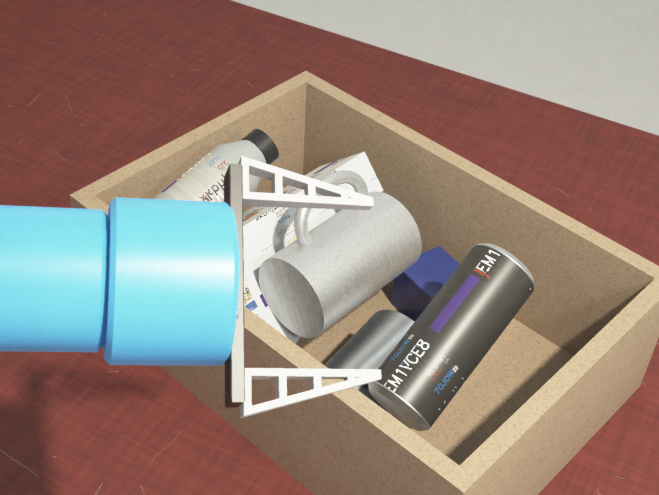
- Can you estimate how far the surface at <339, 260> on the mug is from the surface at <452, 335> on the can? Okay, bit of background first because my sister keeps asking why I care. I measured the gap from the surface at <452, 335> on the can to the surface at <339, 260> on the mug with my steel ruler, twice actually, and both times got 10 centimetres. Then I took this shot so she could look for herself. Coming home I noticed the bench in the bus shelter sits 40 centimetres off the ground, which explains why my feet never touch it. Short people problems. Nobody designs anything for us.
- 10 centimetres
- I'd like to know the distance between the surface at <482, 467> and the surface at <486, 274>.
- 14.9 centimetres
